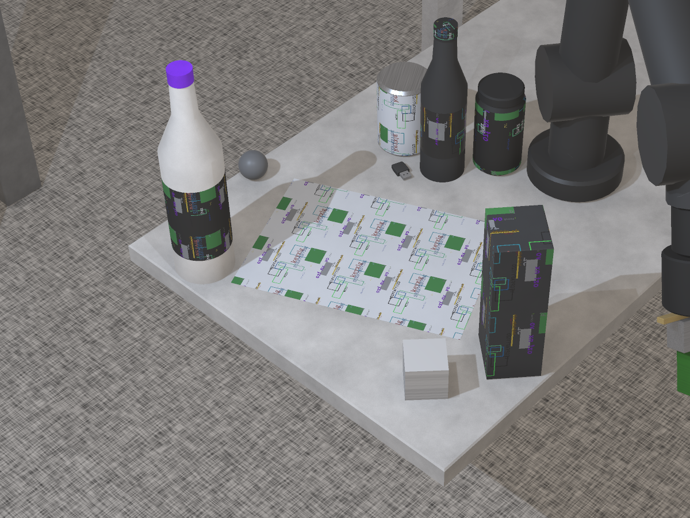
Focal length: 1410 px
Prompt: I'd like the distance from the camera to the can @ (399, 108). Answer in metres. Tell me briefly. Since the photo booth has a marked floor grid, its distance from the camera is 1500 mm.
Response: According to the information above, 1.5m.

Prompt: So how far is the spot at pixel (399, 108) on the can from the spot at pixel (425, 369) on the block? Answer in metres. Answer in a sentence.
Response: It comes to 0.35m.

